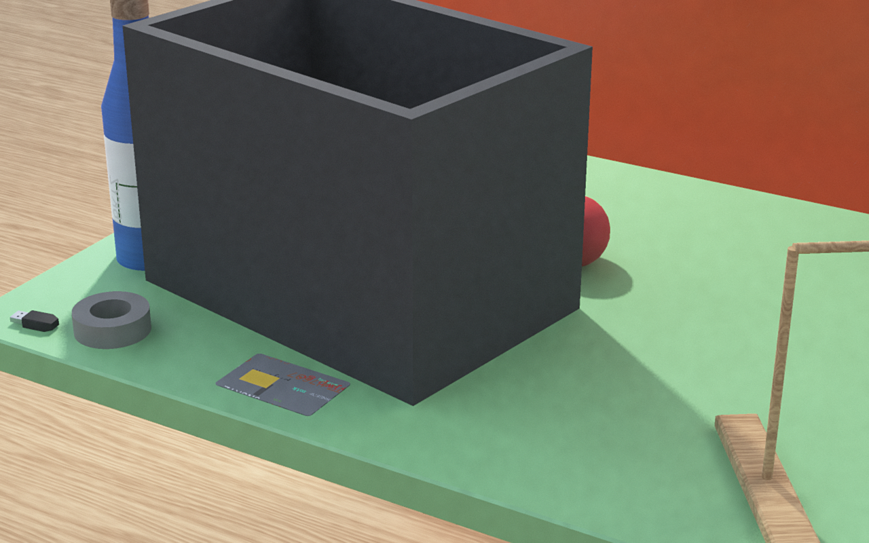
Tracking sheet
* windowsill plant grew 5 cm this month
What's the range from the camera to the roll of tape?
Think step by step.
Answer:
True size ≈ 5.9 cm
Endpoints: (72, 324), (150, 315)
Size in the image = sqrt((150 - 72)^2 + (324 - 315)^2) = 79 px
Focal length ≈ 1560 px
Depth = focal length * true size / size in the image = 1560 * 5.9 / 79 = 116.5 cm
